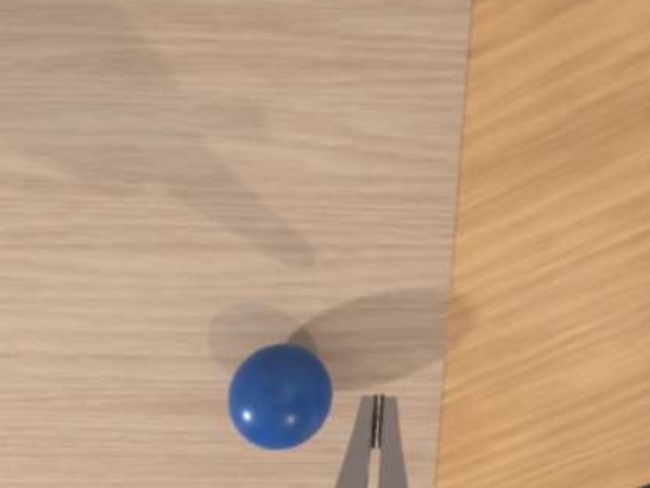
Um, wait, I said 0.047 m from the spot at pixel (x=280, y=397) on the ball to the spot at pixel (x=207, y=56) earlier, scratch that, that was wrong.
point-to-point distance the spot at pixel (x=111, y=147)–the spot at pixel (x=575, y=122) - 0.197 m
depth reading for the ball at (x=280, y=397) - 0.19 m
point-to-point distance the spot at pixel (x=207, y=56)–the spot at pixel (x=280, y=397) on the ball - 0.141 m
